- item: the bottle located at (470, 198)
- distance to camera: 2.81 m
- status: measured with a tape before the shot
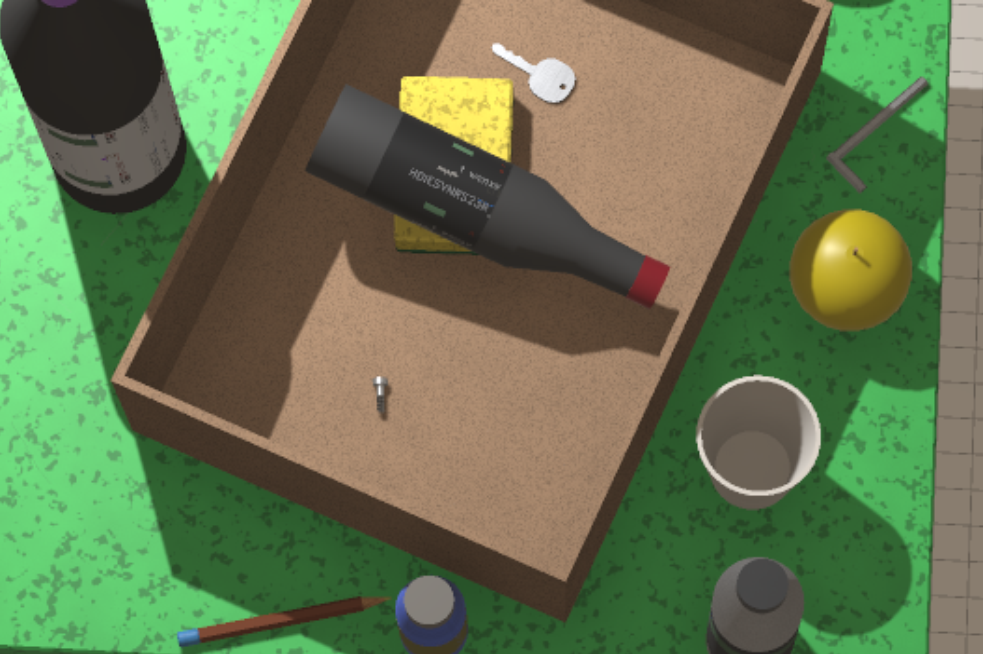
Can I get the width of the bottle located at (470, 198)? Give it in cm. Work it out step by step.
Distance = 281.0 cm (as stated)
Opposite edges: (471, 251), (513, 164)
Span in the image = √((513 - 471)² + (251 - 164)²) = 97 px
Focal length ≈ 3880 px
Actual span = distance · span in the image / focal length = 281.0 · 97 / 3880 = 7.0 cm
